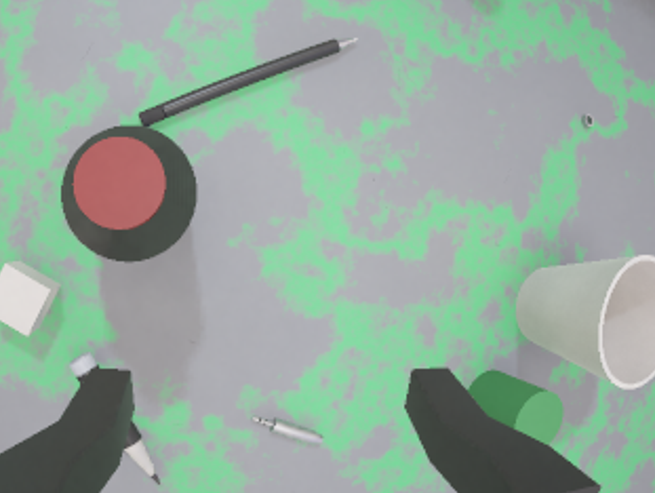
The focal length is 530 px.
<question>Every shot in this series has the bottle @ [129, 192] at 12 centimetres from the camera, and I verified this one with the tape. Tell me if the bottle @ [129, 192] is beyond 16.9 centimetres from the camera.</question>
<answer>no</answer>
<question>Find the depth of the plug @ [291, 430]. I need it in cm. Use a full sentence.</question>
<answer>The distance from the camera to the plug @ [291, 430] is 23.6 centimetres.</answer>
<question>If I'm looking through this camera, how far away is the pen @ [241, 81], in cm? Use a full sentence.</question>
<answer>The range from the camera to the pen @ [241, 81] is 22.5 centimetres.</answer>
